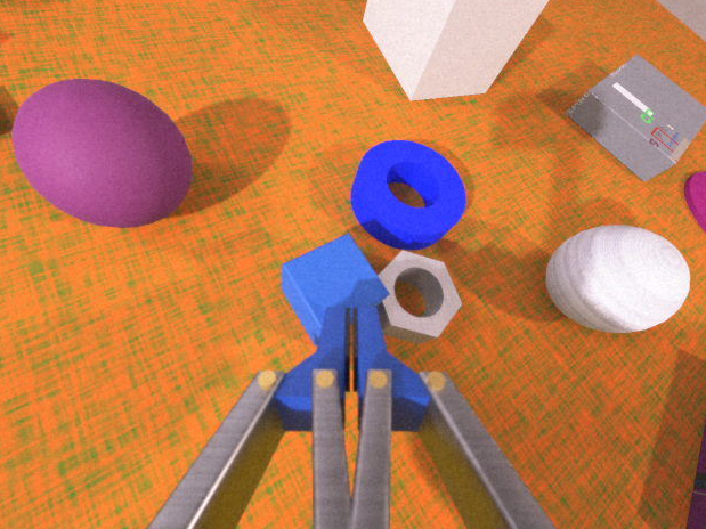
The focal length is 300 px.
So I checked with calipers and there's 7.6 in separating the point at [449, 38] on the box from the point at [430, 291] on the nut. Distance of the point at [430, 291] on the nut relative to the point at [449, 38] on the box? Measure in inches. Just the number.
7.6
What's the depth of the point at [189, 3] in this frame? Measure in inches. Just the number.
10
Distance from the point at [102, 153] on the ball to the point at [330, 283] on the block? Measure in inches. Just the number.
4.2
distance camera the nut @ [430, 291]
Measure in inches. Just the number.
7.2
